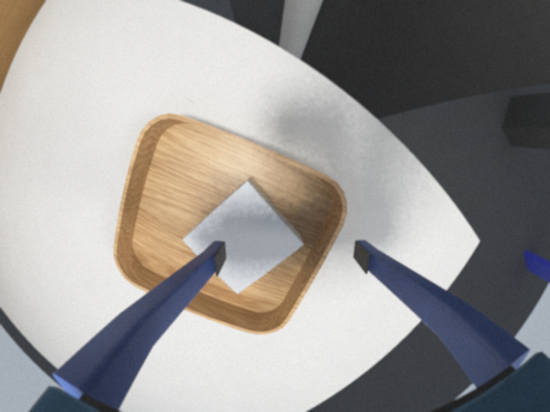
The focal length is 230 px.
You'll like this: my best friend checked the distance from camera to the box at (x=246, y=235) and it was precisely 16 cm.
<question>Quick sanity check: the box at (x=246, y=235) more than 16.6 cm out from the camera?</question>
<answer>No.</answer>
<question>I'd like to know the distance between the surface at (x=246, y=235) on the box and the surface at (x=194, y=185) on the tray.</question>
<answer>5.9 cm.</answer>
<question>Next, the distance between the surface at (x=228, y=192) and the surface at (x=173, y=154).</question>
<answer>5.6 cm.</answer>
